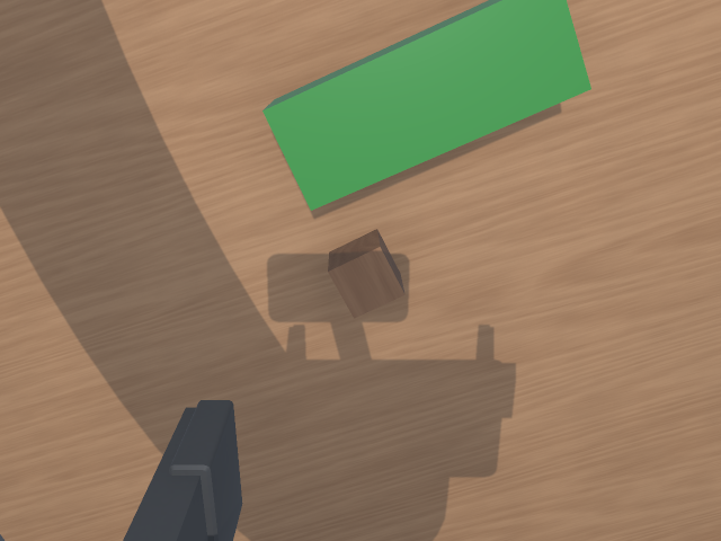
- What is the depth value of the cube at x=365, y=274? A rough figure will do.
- 35 centimeters
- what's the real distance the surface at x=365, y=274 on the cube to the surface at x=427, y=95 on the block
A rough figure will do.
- 11 centimeters
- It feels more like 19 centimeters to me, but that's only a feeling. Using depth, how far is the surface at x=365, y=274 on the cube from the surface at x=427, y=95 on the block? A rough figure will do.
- 11 centimeters
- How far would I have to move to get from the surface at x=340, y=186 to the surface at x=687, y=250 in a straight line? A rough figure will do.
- 23 centimeters
